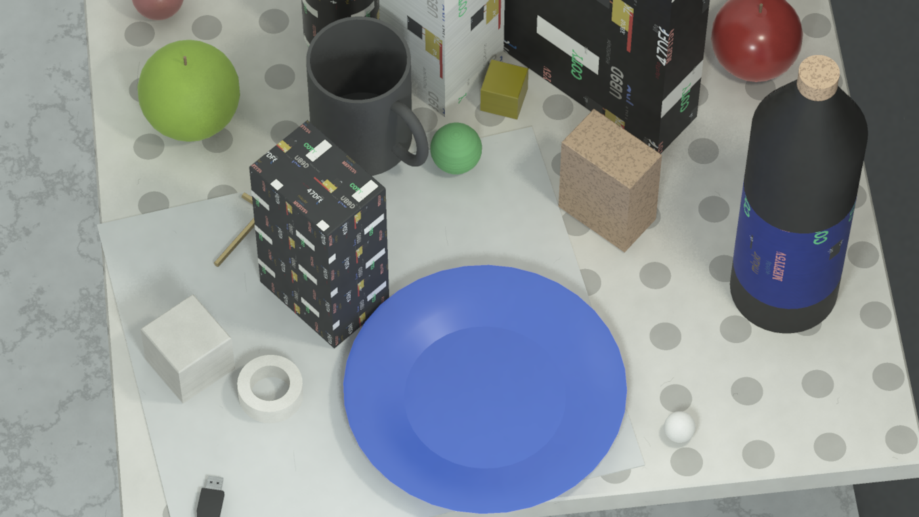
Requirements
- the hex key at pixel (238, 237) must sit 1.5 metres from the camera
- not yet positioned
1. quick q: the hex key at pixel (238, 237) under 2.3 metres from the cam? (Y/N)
N.
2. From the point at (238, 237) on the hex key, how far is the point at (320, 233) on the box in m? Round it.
~0.2 metres.
